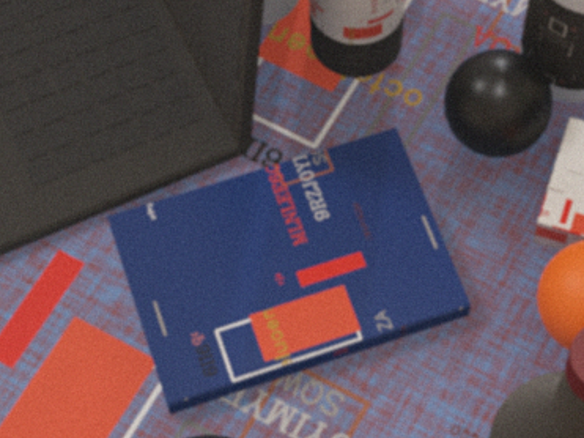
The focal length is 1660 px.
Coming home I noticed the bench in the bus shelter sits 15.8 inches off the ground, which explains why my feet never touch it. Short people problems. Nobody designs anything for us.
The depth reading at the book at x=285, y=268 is 38.7 inches.
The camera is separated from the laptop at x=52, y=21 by 42 inches.
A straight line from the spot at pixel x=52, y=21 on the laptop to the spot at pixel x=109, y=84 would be 2.4 inches long.
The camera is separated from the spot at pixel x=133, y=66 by 41.3 inches.
